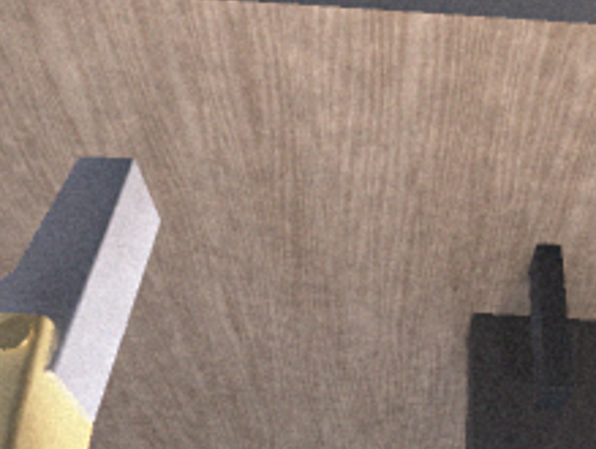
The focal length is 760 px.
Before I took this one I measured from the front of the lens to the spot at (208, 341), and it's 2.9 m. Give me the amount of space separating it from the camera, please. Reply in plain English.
The camera is 2.9 m from the spot at (208, 341).
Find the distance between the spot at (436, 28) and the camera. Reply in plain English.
The depth is 1.53 m.
